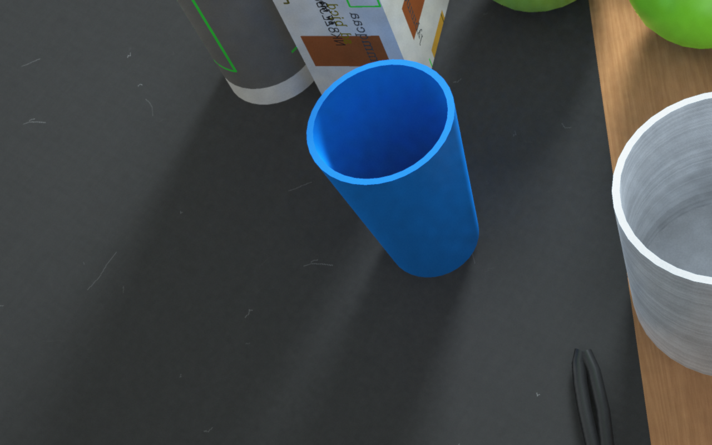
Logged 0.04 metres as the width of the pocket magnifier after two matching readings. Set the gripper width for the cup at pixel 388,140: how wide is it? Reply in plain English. Approximately 0.06 metres.
